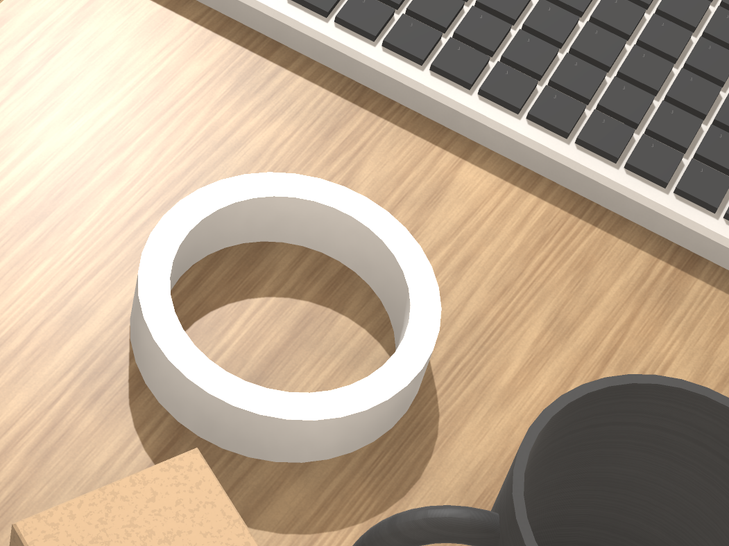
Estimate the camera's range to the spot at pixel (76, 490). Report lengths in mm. Roughly 661 mm from the viewpoint.
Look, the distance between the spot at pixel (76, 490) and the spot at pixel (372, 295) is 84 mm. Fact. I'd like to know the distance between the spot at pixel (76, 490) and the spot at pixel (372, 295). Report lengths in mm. 84 mm, as you mentioned.
